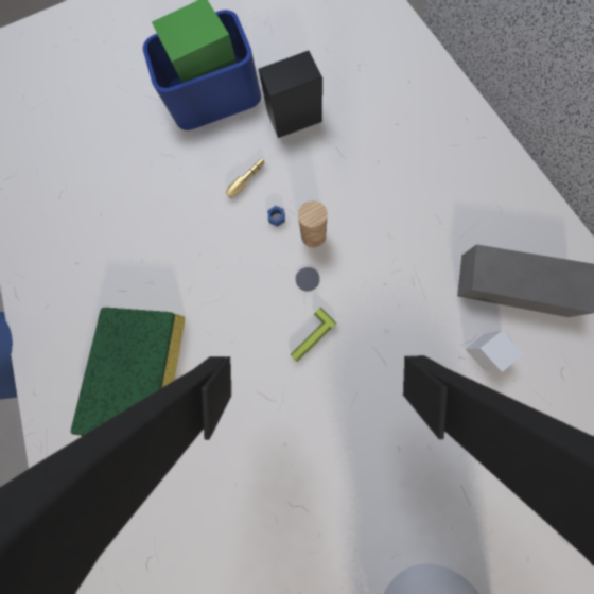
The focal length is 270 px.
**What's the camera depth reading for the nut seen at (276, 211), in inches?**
10.3 inches

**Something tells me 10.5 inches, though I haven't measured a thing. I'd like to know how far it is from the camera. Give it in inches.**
10.3 inches

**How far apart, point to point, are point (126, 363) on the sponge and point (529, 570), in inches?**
13.1 inches

